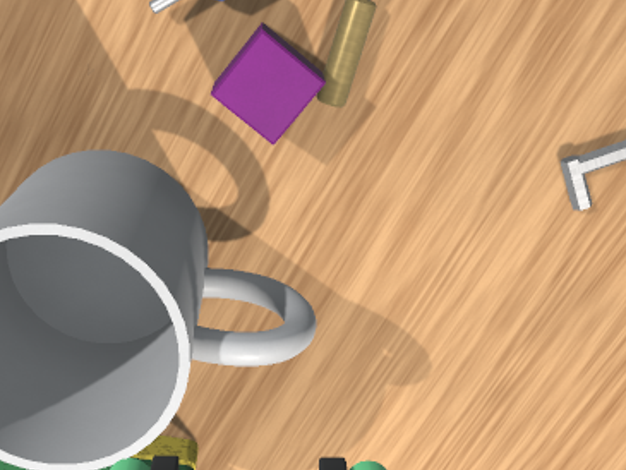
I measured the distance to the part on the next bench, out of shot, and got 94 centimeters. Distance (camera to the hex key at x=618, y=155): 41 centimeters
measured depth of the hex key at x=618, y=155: 41 centimeters
